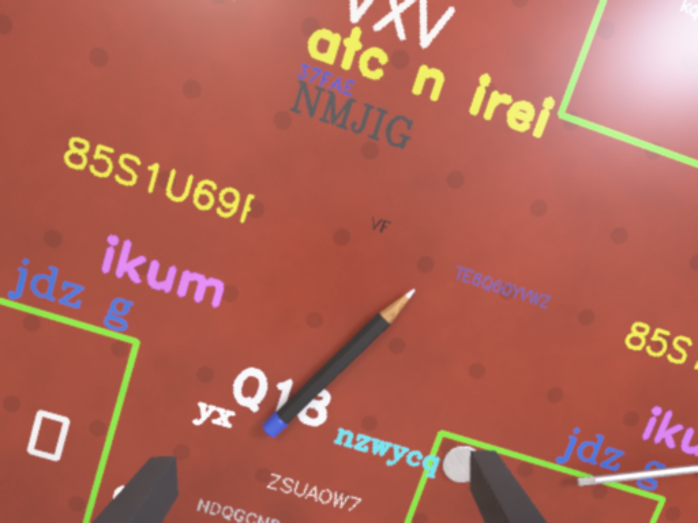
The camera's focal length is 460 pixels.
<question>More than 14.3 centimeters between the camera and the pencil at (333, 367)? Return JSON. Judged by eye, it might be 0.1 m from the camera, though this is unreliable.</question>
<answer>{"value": true}</answer>
